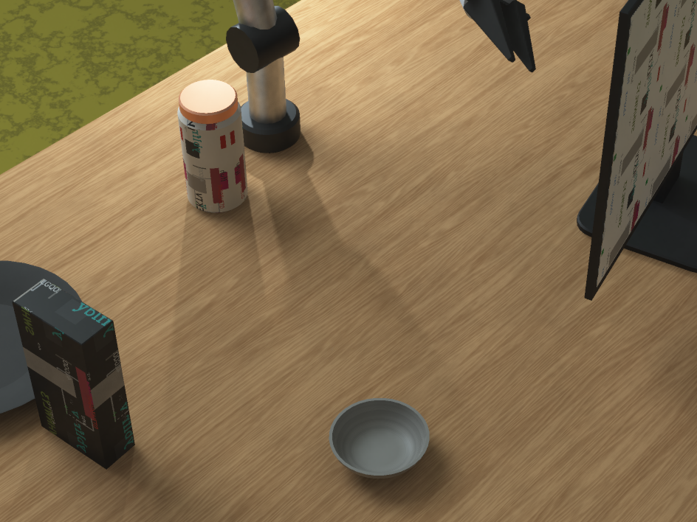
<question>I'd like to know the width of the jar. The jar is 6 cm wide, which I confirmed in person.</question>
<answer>6 cm</answer>
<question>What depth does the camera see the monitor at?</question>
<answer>137 cm</answer>
